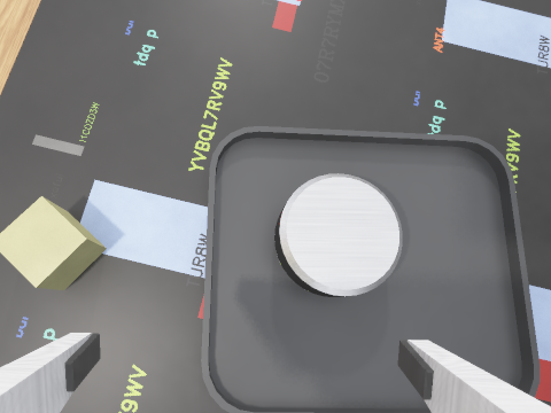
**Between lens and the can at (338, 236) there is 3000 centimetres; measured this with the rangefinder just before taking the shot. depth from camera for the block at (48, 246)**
Approx. 22.3 centimetres.

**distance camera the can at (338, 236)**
I think there's been a mix-up: it looks like 25.3 centimetres, not 3000 centimetres.

